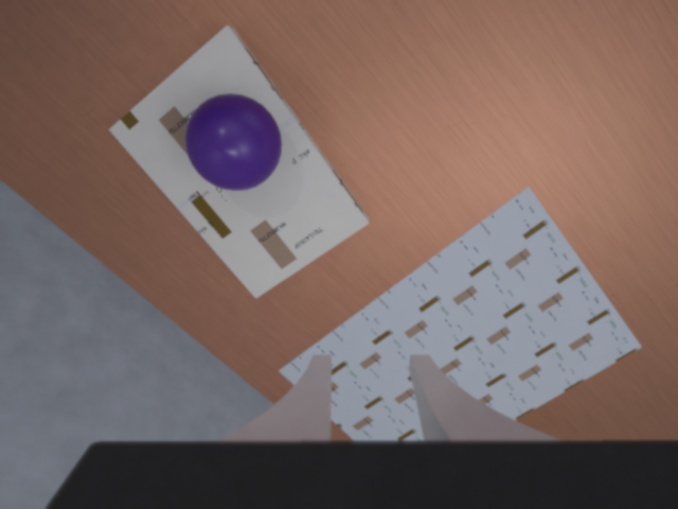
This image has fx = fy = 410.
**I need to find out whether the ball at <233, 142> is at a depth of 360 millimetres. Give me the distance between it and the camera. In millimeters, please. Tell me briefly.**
The ball at <233, 142> has a depth from the camera of 262 millimetres.

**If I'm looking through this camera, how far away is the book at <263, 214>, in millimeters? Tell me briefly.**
The range from the camera to the book at <263, 214> is 347 millimetres.

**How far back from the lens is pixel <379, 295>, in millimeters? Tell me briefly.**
The range from the camera to pixel <379, 295> is 394 millimetres.

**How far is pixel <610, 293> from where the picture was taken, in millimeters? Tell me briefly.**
Pixel <610, 293> has a depth from the camera of 387 millimetres.

